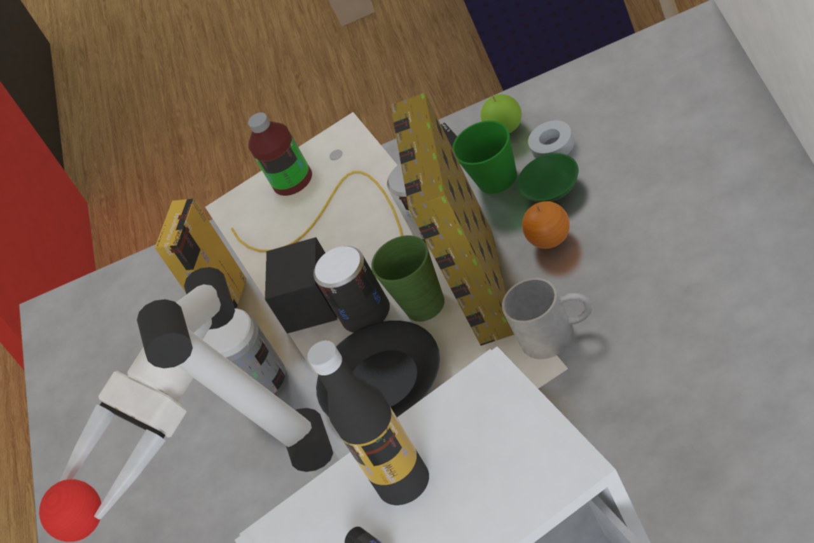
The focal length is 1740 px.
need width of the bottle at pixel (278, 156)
6cm
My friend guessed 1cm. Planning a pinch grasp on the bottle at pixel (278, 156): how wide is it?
6cm
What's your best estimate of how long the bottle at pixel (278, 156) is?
14cm
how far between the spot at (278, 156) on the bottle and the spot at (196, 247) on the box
24cm
